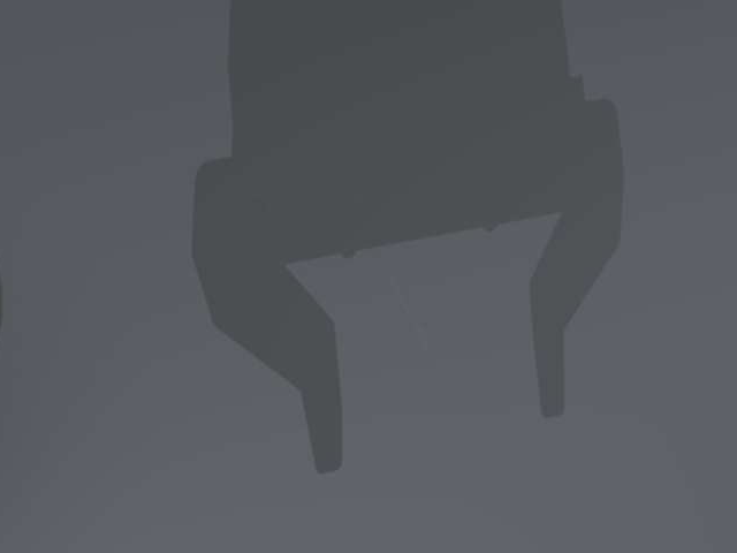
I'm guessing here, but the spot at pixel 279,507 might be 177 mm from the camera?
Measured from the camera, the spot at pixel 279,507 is 160 mm away.
